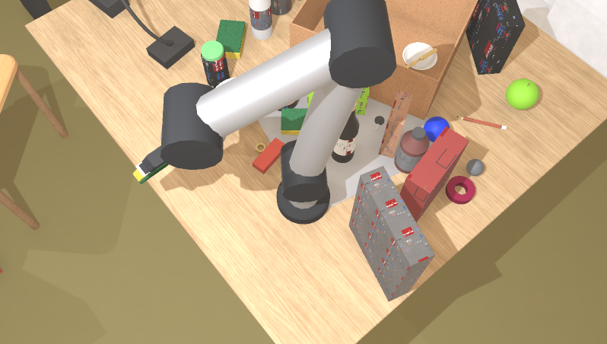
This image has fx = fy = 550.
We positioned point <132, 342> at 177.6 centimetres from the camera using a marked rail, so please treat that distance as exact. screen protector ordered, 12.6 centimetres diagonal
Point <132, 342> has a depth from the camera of 177.6 centimetres.
